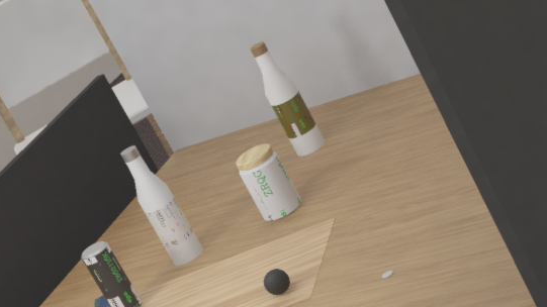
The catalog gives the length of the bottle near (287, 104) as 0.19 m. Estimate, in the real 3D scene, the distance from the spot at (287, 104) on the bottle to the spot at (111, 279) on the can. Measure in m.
0.43 m
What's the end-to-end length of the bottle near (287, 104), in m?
0.19 m
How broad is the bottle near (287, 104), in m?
0.04 m
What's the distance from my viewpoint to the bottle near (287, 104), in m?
2.64 m
